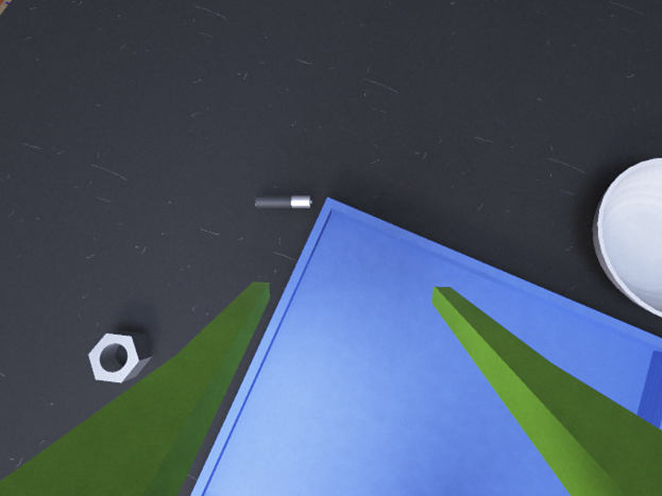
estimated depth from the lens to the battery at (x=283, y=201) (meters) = 0.243
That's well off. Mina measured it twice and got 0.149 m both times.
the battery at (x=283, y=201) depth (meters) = 0.149
